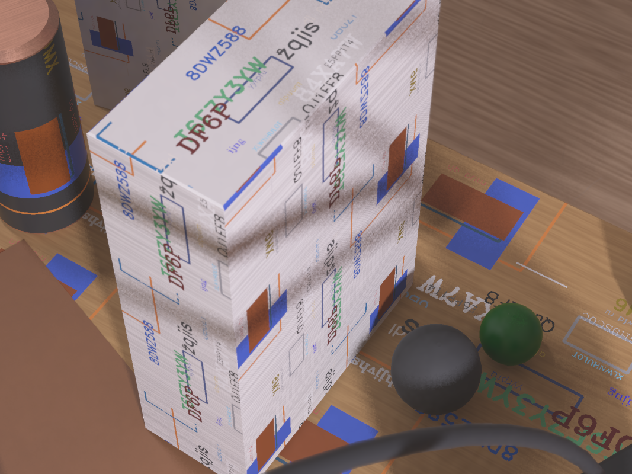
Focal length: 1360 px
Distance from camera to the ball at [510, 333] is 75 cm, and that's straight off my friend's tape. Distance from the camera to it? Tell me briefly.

Depth: 75 cm.

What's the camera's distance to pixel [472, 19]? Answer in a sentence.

It's 215 cm away.

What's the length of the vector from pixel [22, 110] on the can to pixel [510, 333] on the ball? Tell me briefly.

Straight line: 29 cm.

